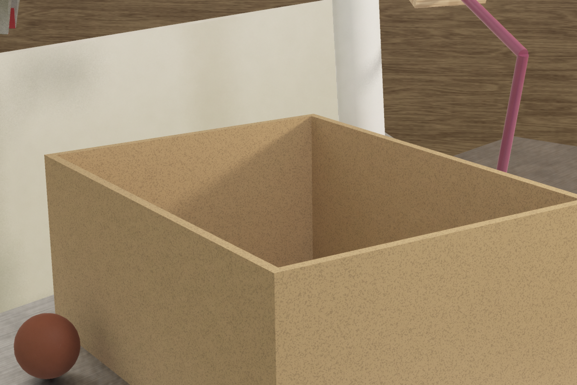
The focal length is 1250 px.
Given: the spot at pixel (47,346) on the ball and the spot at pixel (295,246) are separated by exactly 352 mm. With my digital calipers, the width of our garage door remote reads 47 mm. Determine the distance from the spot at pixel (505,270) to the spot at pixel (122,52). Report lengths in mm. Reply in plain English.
A straight line from the spot at pixel (505,270) to the spot at pixel (122,52) would be 916 mm long.
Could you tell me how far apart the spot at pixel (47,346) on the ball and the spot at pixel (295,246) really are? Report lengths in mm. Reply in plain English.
From the spot at pixel (47,346) on the ball to the spot at pixel (295,246) it is 352 mm.
